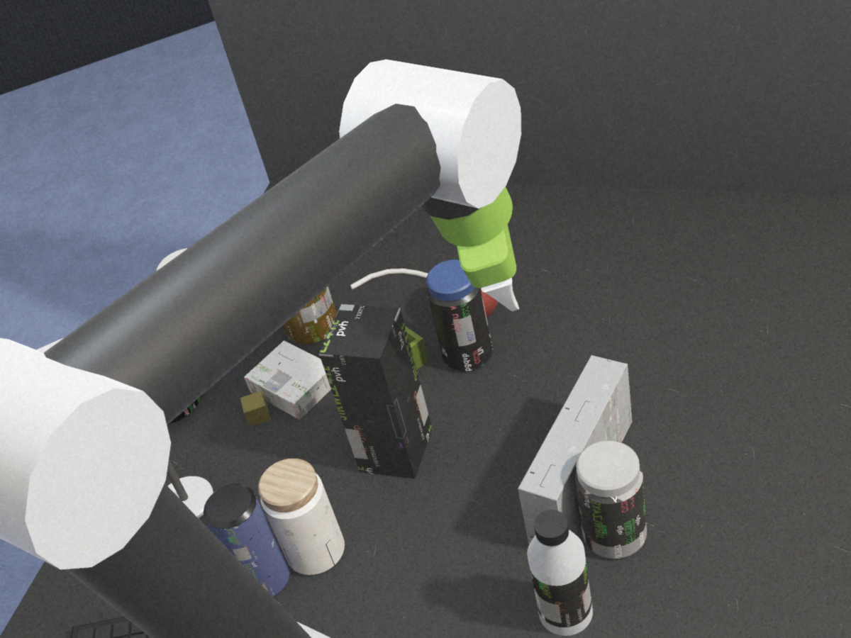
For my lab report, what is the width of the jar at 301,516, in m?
about 0.061 m
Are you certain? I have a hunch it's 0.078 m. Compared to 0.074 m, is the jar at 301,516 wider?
no
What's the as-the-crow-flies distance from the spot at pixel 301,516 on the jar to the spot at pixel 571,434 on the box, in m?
about 0.28 m
